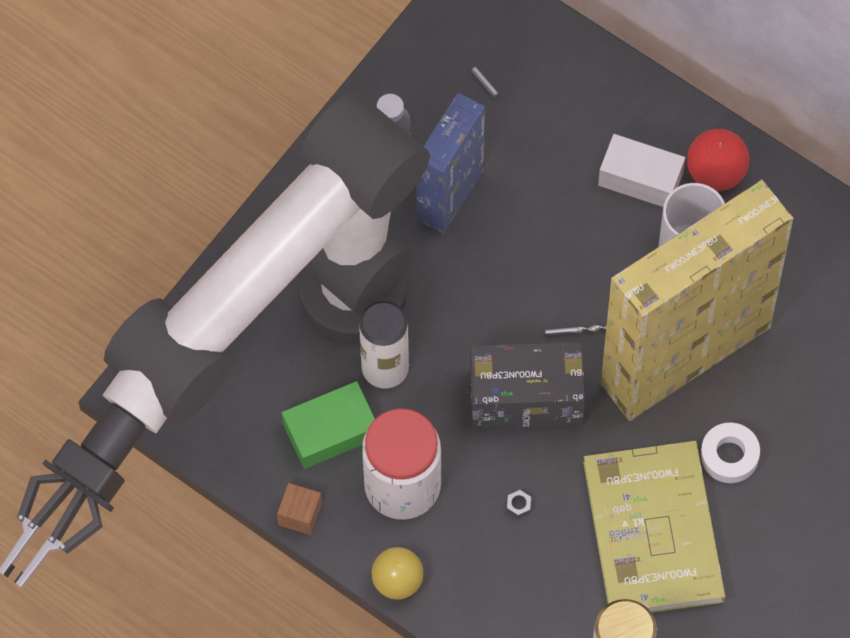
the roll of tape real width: 0.06 m.
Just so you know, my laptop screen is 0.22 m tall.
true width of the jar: 0.08 m.
